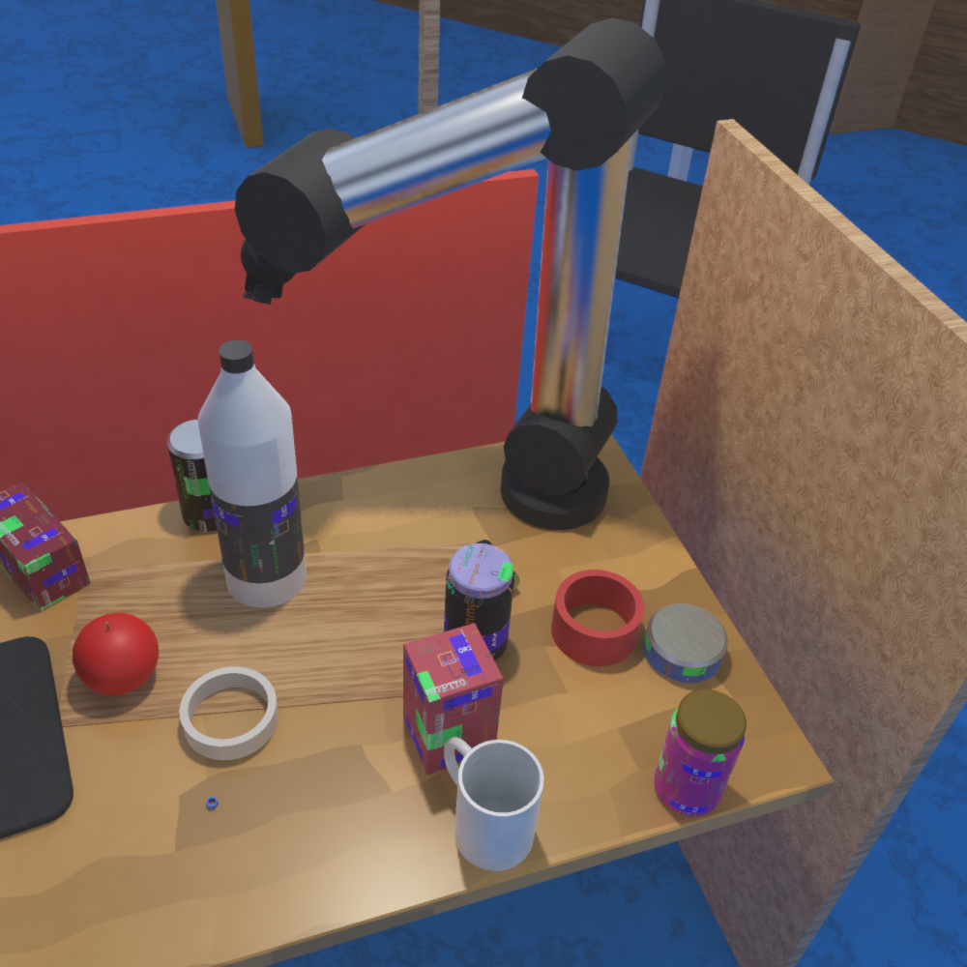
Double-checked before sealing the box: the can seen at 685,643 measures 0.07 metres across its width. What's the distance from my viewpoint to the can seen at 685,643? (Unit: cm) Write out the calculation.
Actual span = 7.0 cm, as given
Edge pixels: (645, 633), (724, 653)
Apparent span = √((724 − 645)² + (653 − 633)²) = 81 px
Focal length ≈ 1030 px
Depth = focal length × actual span ÷ apparent span = 1030 × 7.0 ÷ 81 = 89.0 cm
